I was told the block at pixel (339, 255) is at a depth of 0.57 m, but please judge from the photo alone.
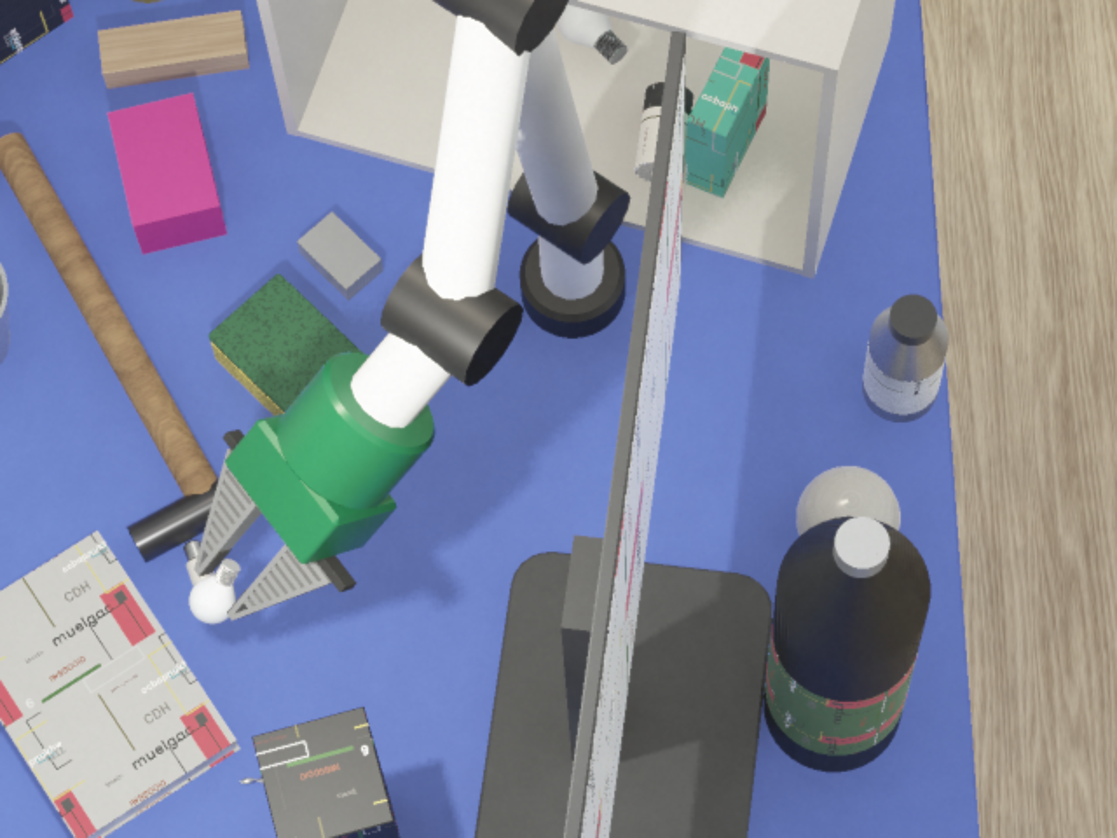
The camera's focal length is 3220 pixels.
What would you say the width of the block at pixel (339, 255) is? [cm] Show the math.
Depth ≈ 216.0 cm
Endpoints: (321, 274), (358, 237)
Apparent size = √((358 - 321)² + (274 - 237)²) = 52 px
True size = depth × apparent size / focal length = 216.0 × 52 / 3220 = 3.5 cm
